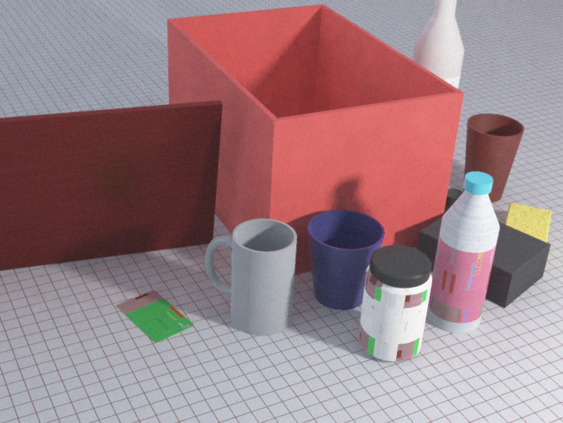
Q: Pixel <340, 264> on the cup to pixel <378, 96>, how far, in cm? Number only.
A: 34.9
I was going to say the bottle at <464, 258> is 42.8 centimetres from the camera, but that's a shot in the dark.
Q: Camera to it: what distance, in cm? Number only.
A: 94.4
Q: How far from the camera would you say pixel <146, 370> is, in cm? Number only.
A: 91.6
